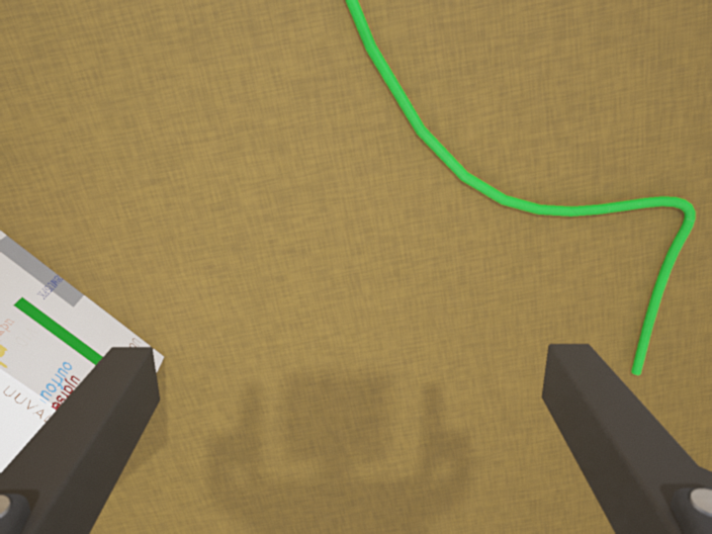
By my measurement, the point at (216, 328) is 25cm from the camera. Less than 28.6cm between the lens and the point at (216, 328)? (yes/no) yes
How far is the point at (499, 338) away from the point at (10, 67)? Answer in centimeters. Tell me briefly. 21.7cm
